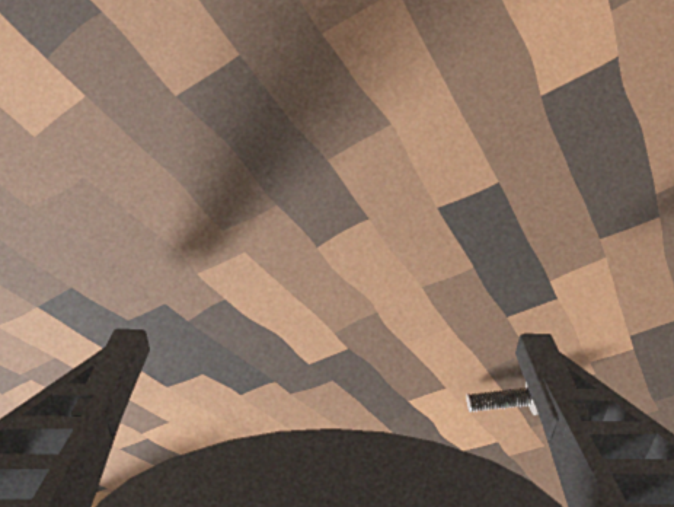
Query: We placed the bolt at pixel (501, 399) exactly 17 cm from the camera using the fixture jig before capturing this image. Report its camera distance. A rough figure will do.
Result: It's 17 cm, as stated.
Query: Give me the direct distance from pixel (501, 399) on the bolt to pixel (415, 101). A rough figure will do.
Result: Straight line: 10 cm.
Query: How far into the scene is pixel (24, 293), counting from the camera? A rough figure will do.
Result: 13 cm.
